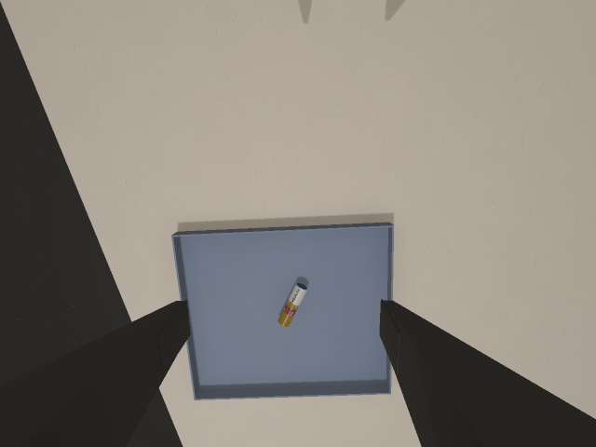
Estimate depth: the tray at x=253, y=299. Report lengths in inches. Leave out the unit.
18.2
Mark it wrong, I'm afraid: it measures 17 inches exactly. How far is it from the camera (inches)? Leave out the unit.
17
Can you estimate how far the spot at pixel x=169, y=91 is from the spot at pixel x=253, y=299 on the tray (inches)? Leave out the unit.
11.4
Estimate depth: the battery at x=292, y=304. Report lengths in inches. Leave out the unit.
16.3
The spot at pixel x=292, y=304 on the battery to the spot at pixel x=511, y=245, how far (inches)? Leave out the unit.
12
